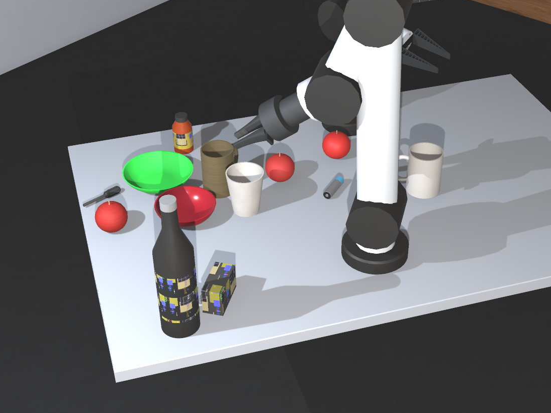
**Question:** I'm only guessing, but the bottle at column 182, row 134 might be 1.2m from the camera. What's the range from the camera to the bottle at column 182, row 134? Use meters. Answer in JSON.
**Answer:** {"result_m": 2.25}

